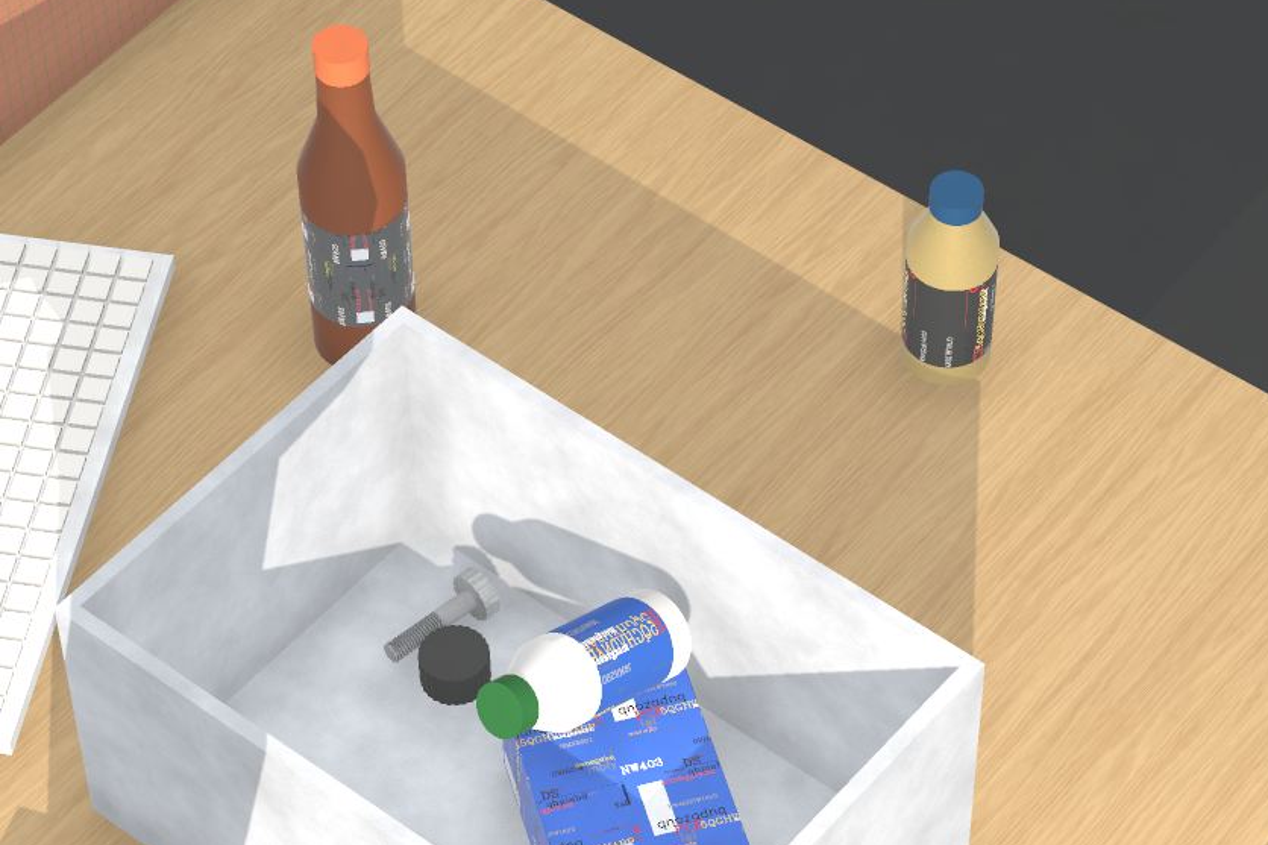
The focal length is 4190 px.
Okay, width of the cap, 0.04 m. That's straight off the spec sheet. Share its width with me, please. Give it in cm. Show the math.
Actual size = 4.0 cm (as stated)
No estimate is needed, so the answer is 4.0 cm.
